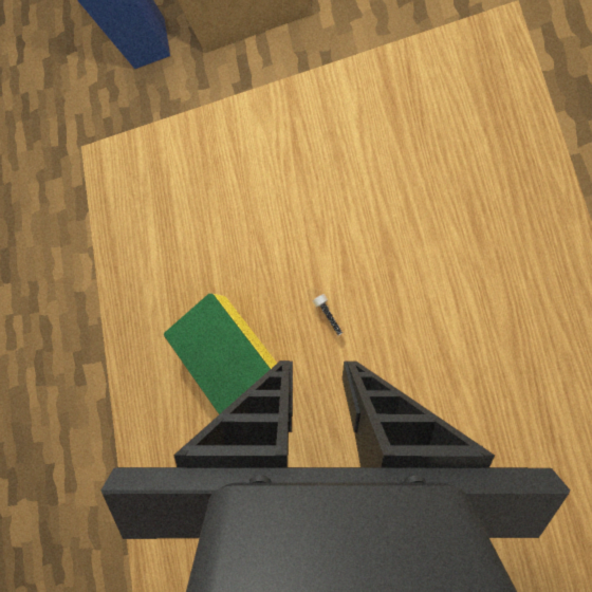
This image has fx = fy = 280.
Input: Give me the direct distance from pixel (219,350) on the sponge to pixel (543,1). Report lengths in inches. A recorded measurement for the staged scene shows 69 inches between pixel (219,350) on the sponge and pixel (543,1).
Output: 69 inches.
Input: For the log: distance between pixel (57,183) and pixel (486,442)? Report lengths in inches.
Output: 74.3 inches.
